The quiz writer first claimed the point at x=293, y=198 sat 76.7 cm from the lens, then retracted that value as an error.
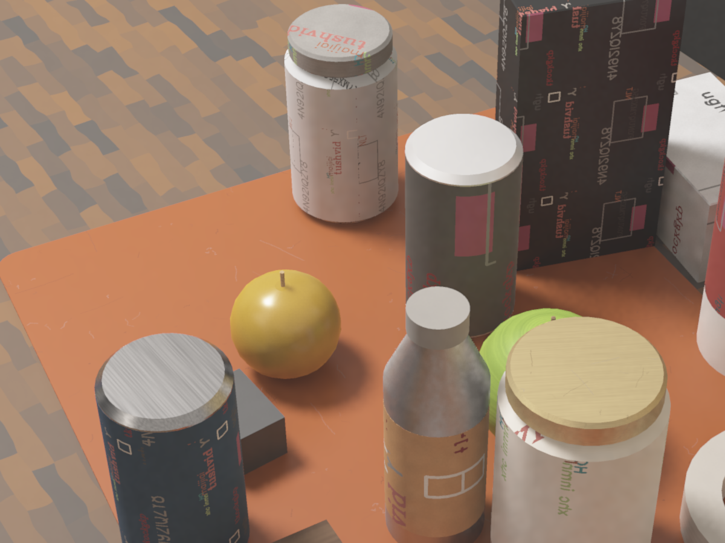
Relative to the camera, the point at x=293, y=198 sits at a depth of 105 cm.
